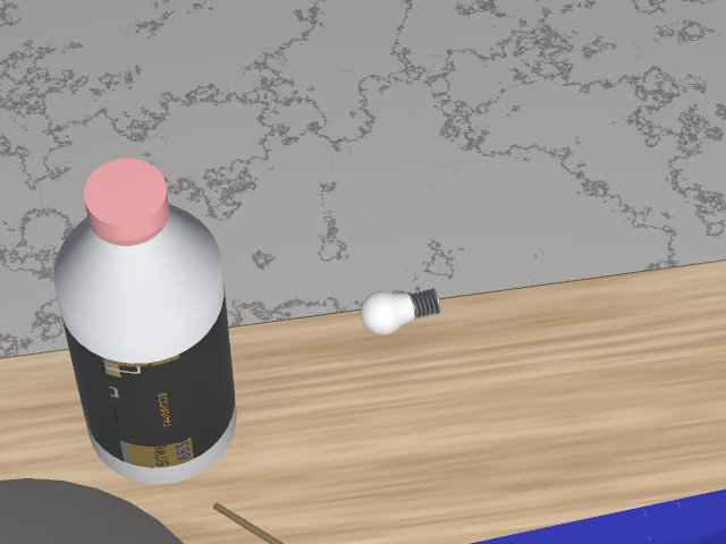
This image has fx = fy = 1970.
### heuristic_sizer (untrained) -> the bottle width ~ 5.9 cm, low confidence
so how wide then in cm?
~6.2 cm

